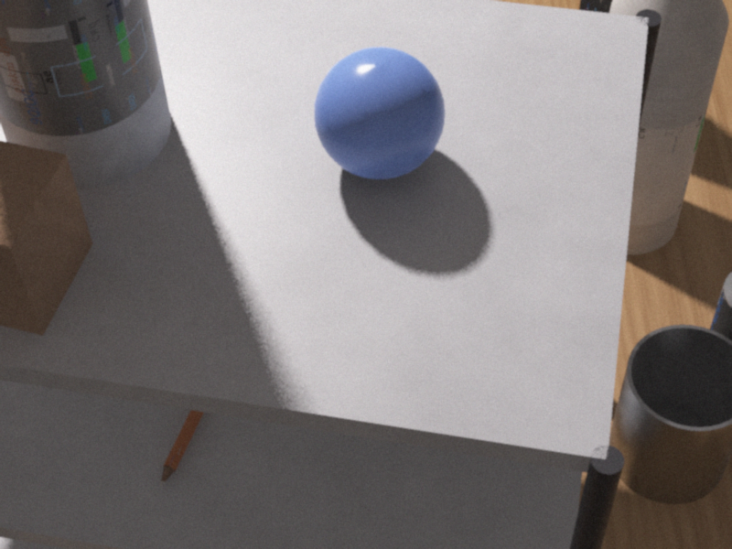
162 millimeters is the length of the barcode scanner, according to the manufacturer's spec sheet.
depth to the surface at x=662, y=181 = 1056 millimeters
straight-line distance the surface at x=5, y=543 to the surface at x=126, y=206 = 398 millimeters
